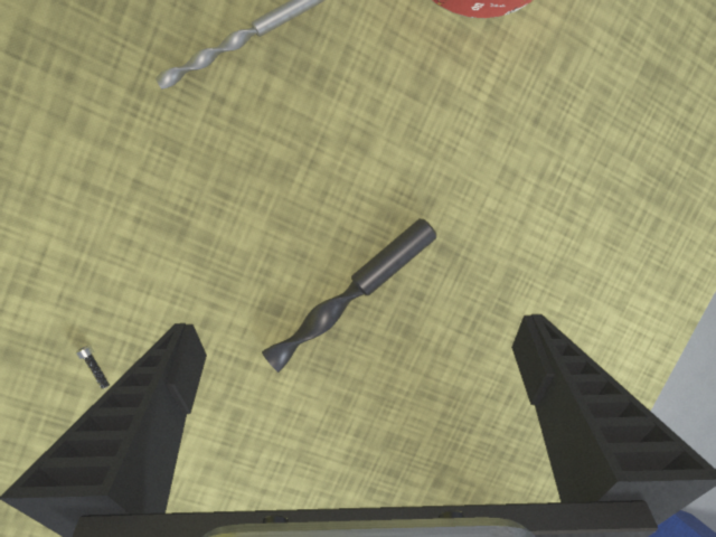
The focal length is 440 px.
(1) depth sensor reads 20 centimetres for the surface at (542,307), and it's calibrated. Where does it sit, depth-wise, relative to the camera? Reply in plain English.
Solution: I'll go with the given 20 centimetres.
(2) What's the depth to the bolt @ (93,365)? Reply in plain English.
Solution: The depth is 16.7 centimetres.
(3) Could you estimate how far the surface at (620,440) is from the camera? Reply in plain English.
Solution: 9.1 centimetres from the camera.
